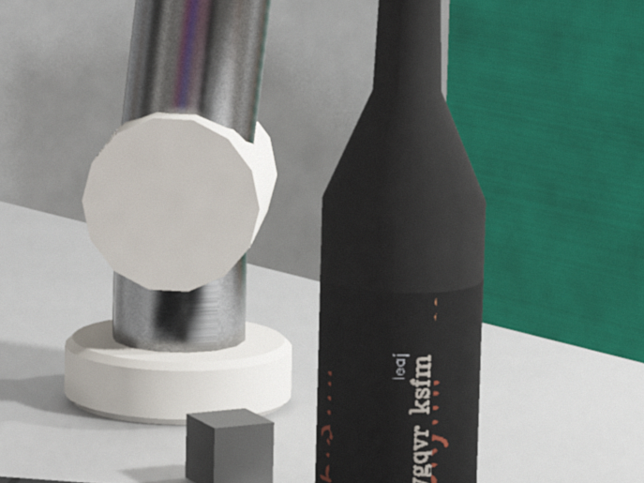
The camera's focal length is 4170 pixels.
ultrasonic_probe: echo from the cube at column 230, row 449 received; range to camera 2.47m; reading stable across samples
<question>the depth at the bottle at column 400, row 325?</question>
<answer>Depth: 2.21m.</answer>
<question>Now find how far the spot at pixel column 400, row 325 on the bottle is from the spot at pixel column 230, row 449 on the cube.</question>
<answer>It comes to 0.29m.</answer>
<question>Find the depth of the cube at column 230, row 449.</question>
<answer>It's 2.47m.</answer>
